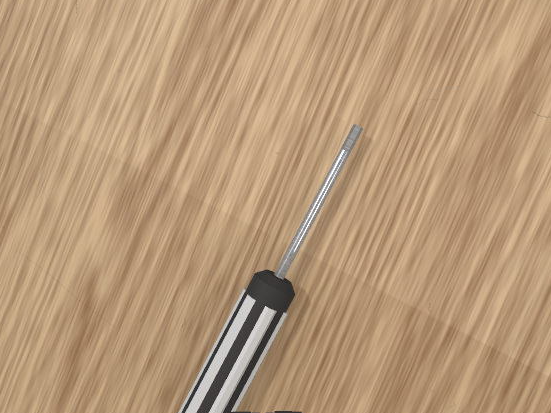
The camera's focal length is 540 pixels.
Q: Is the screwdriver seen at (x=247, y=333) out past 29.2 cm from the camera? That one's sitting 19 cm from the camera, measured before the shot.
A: No
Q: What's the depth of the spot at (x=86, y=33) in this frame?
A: 21.5 cm
